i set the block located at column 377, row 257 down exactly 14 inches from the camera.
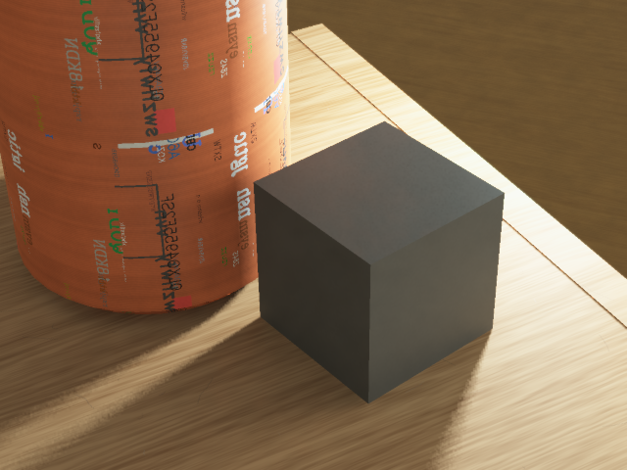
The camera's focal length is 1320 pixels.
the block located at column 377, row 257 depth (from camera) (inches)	14
